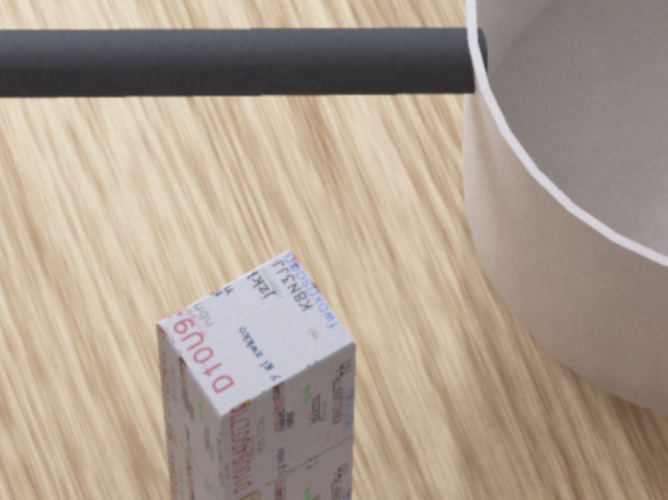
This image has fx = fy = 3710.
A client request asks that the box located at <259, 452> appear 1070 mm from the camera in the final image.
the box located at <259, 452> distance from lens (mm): 1090
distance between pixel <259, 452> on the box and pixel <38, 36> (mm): 170
